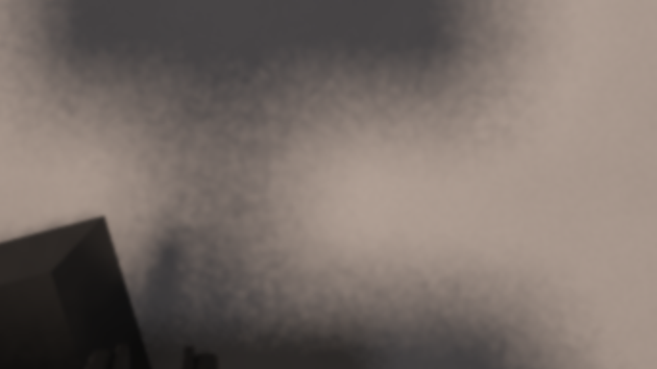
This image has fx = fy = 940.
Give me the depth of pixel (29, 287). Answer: about 12cm
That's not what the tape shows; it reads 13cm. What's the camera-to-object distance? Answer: 13cm
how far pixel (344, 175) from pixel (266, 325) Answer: about 3cm
